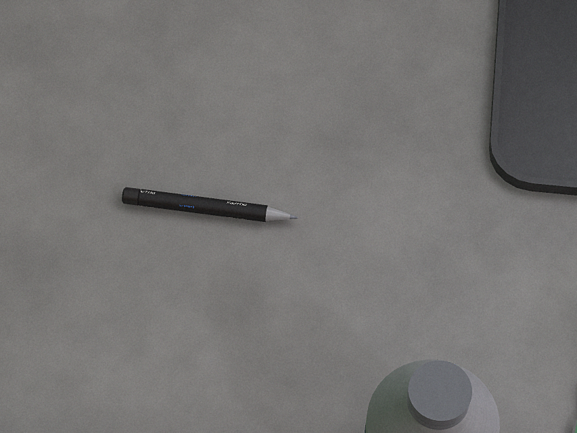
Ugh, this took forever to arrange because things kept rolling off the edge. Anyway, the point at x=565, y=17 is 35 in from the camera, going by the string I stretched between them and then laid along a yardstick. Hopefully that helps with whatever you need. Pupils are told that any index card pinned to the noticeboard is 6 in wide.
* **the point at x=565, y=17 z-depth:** 35 in
